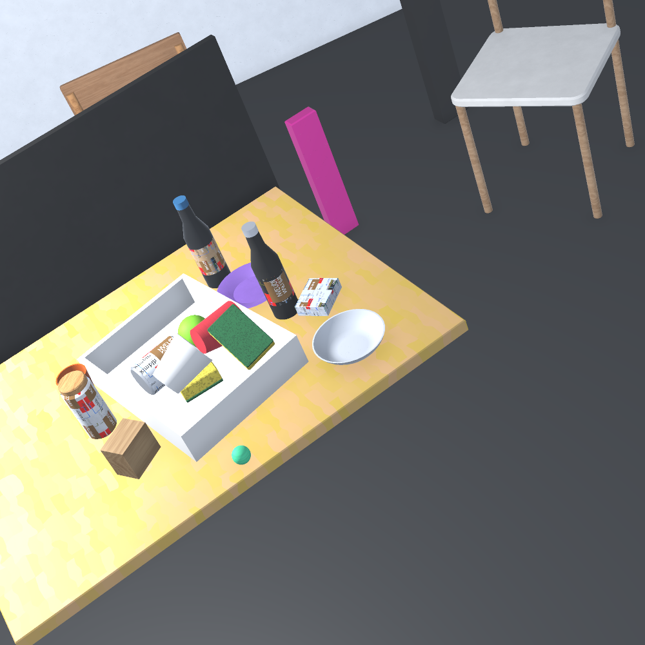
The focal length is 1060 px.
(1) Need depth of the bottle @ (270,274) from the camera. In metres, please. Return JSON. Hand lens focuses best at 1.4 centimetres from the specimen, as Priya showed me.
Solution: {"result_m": 2.14}
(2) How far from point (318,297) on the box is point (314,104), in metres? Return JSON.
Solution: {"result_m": 2.48}
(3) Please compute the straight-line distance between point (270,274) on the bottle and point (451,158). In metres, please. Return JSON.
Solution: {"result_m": 1.91}
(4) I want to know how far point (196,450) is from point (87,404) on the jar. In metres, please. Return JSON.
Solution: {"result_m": 0.25}
